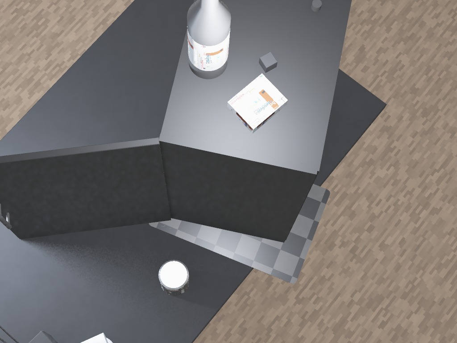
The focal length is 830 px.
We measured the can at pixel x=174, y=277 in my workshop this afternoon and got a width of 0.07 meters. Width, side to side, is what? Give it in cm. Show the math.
Actual size ≈ 7.0 cm (from the question)
There's nothing to calculate: the width is 7.0 cm.
